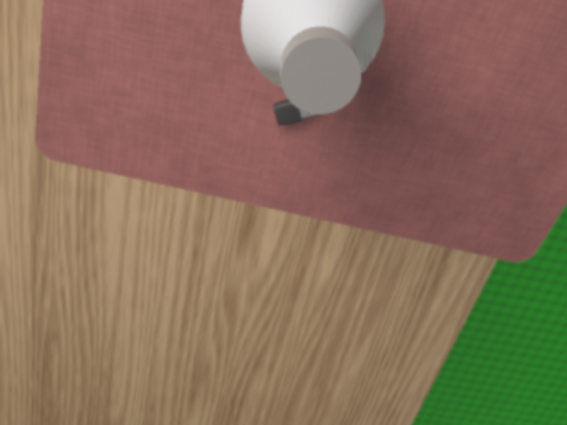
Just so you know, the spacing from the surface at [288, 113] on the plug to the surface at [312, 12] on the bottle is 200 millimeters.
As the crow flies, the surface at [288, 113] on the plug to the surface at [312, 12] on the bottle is 200 millimeters.
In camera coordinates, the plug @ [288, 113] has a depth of 445 millimeters.
